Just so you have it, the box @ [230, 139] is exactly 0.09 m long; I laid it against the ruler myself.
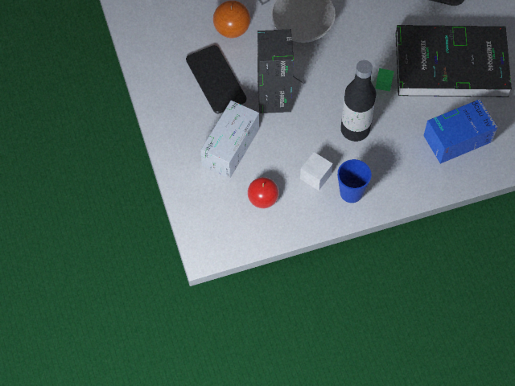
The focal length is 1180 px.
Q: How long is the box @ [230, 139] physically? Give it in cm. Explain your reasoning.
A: Physical size ≈ 9.0 cm (as stated)
There's nothing to calculate: the length is 9.0 cm.
